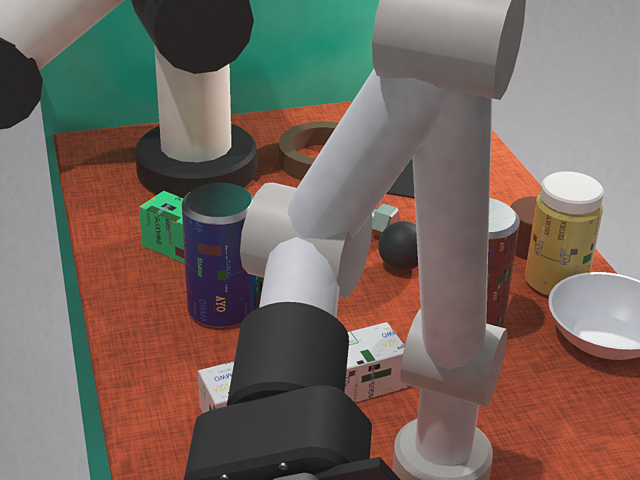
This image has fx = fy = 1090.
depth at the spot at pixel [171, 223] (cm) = 107.5
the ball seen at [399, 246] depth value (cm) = 106.1
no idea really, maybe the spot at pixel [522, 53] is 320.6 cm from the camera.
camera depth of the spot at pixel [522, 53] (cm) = 345.1
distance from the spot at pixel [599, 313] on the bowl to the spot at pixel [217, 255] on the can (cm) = 36.7
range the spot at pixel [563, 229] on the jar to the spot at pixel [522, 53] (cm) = 254.2
